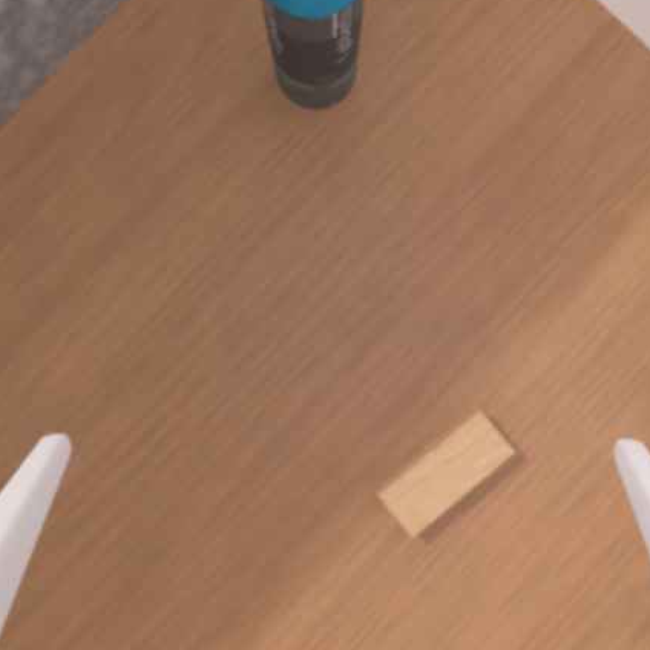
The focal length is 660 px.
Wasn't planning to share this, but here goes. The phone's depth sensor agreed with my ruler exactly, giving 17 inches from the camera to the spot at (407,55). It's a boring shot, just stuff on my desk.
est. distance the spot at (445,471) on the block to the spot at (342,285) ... 5 inches
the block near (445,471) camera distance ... 16 inches
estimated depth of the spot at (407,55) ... 17 inches
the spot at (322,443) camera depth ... 17 inches
